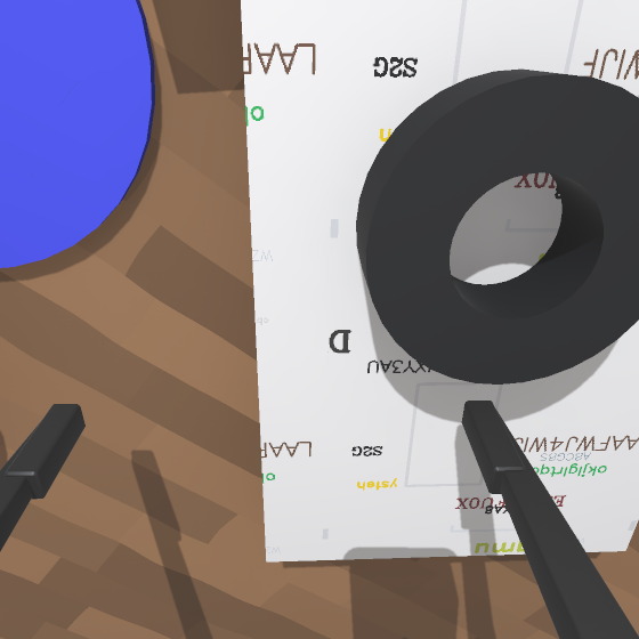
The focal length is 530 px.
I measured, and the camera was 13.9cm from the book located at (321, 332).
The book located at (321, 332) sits 13.9cm from the camera.
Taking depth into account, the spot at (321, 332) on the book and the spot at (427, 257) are 4cm apart.
